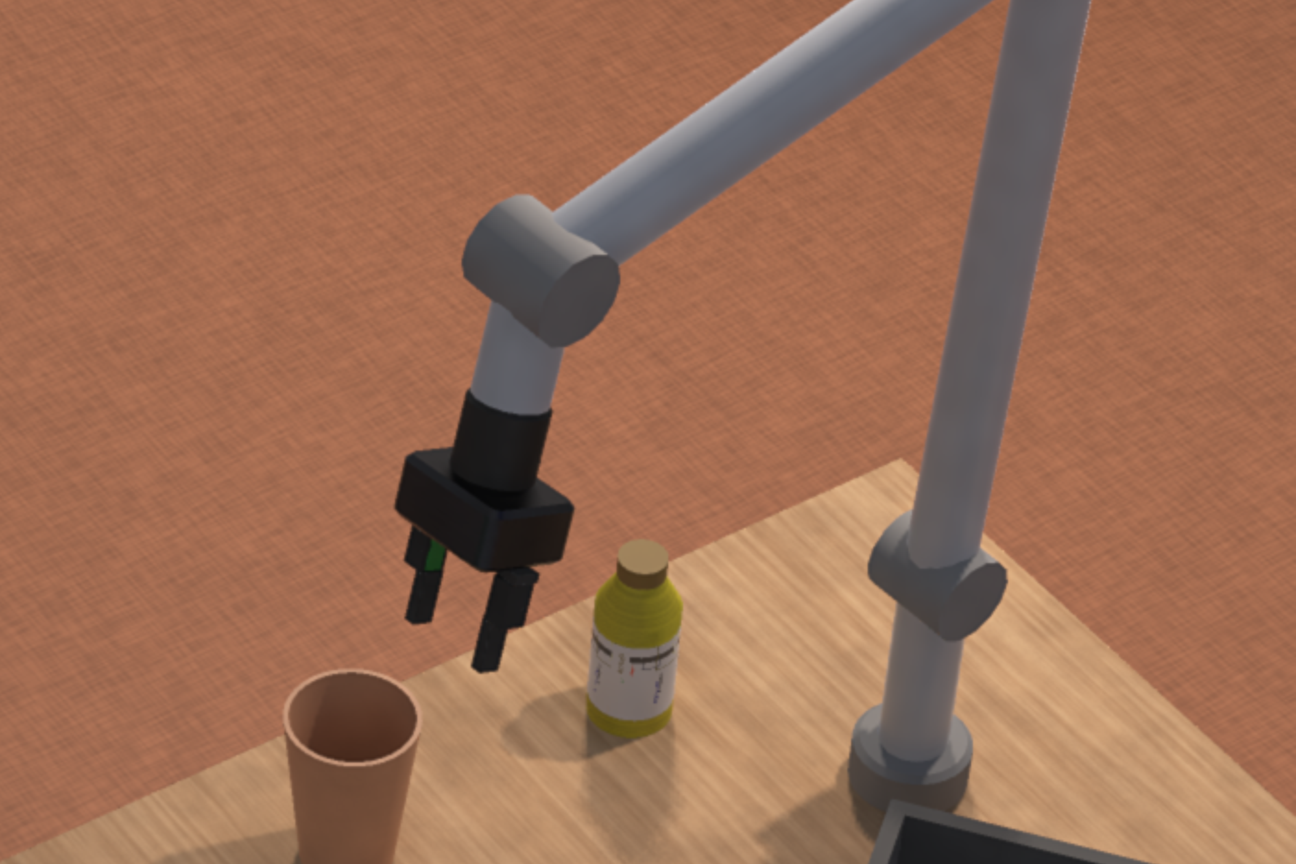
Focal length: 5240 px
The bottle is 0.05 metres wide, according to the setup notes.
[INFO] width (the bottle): 0.05 metres.
